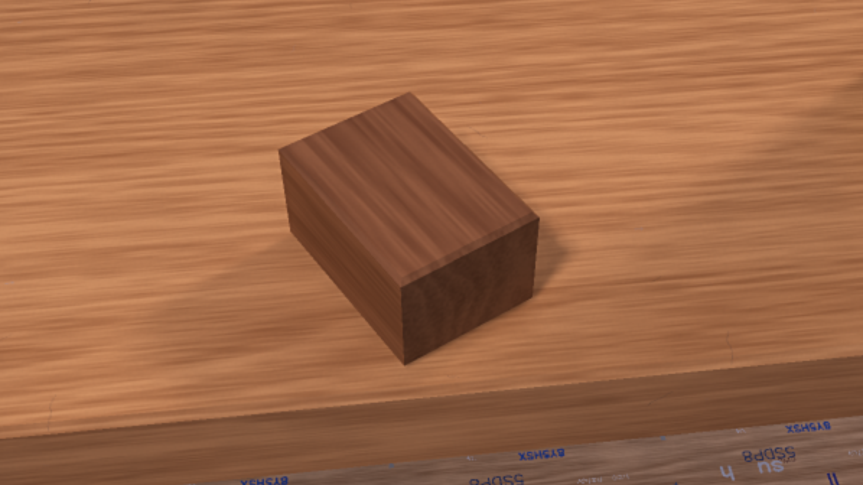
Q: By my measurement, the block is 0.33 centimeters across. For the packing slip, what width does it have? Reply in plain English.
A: I think there's been a mix-up: it looks like 5.9 centimeters, not 0.33 centimeters.
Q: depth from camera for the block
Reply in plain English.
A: Roughly 25.9 centimeters.
